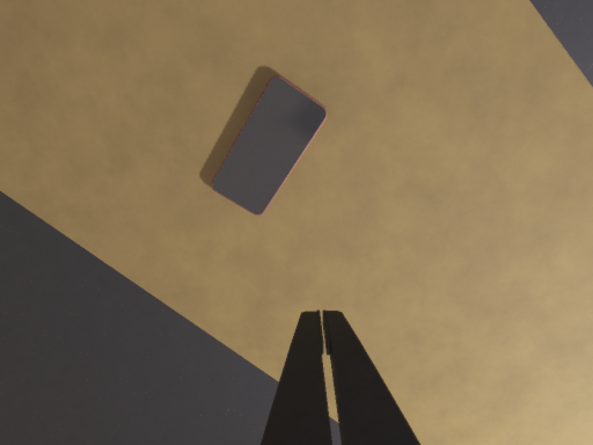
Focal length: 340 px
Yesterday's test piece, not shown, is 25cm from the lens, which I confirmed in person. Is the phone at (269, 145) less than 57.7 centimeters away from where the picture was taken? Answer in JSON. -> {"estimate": true}
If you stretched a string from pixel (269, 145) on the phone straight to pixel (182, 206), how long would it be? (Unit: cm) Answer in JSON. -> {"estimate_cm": 12.8}
